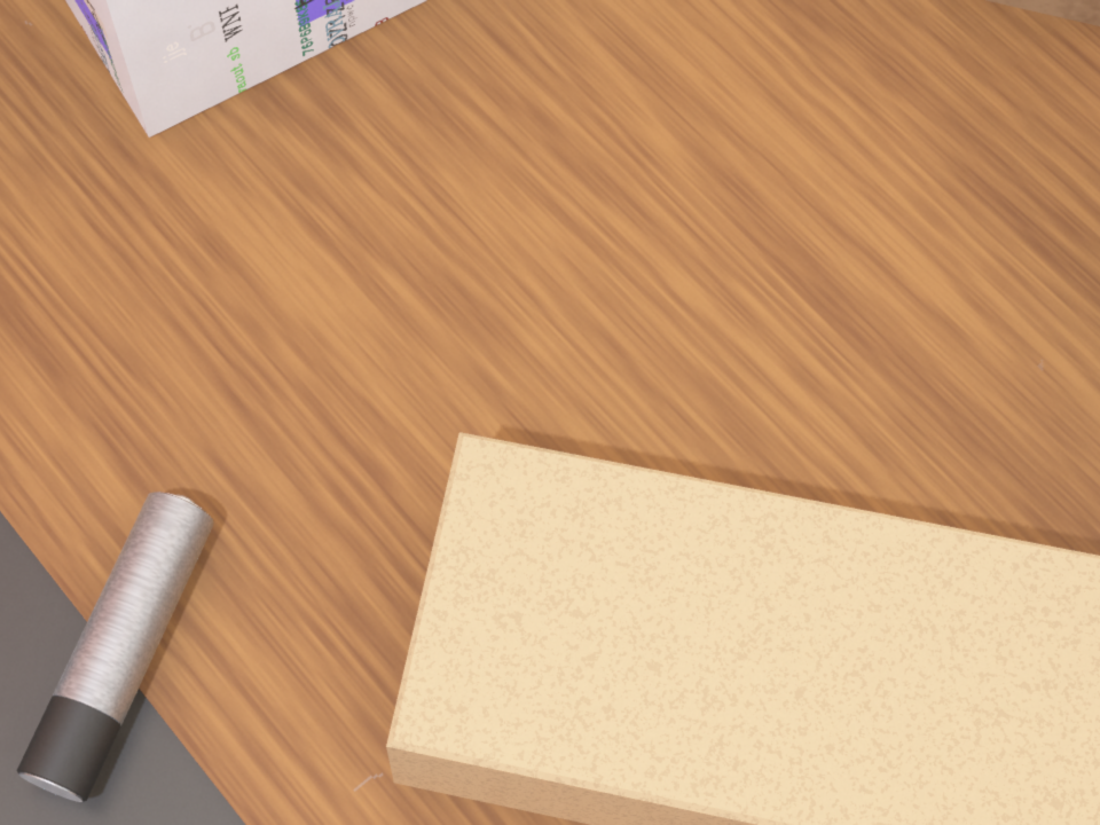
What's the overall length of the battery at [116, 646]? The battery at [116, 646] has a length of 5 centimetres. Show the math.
Real size ≈ 5.0 cm (from the question)
No estimate is needed, so the answer is 5.0 cm.
